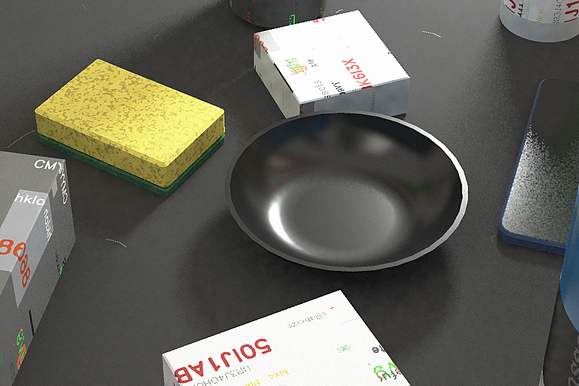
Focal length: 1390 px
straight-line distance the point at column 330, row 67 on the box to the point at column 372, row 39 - 0.04 m
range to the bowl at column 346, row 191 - 0.791 m
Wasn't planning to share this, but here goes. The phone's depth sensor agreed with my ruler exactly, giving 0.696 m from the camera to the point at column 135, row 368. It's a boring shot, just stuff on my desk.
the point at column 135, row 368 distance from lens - 0.696 m
